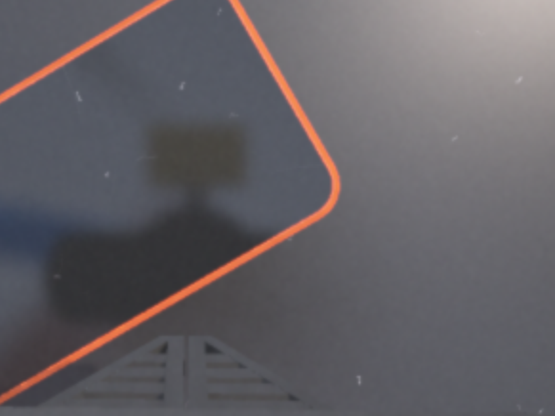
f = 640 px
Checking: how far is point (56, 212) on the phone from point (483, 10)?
about 12.7 centimeters

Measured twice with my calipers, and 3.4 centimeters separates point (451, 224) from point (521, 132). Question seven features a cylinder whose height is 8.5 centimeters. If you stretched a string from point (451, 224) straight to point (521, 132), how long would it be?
3.4 centimeters

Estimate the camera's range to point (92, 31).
about 18.3 centimeters

